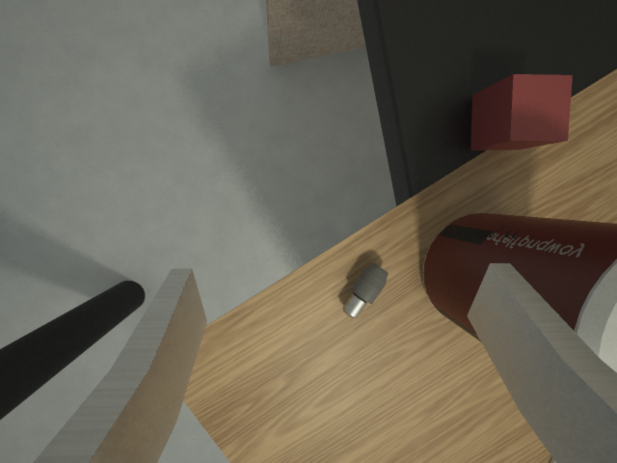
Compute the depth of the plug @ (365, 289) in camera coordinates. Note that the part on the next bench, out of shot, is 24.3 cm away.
The depth is 18.4 cm.
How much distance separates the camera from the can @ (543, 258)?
Maybe 11.9 cm.
